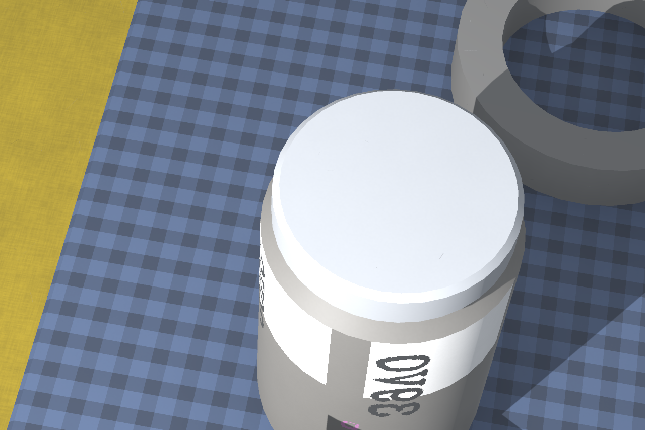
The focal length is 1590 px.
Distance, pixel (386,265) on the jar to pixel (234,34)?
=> 22 centimetres
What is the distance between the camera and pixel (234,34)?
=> 62.5 centimetres
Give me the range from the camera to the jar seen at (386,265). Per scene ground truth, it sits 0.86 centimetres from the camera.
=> About 42.8 centimetres, going by the photo. Is 0.86 centimetres a typo?
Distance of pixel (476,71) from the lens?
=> 59.1 centimetres
